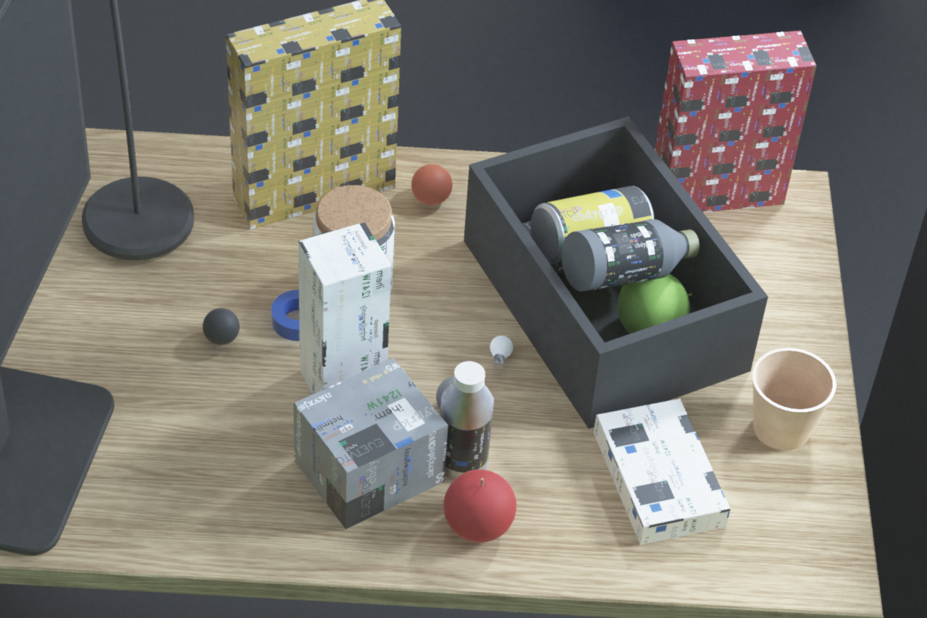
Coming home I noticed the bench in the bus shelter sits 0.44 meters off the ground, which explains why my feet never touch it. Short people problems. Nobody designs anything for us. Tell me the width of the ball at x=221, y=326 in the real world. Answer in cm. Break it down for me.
Depth ≈ 221.1 cm
Opposite edges: (203, 326), (239, 326)
Span in the image = 239 − 203 = 36 px
Focal length ≈ 2080 px
True span = depth × span in the image / focal length = 221.1 × 36 / 2080 = 3.8 cm
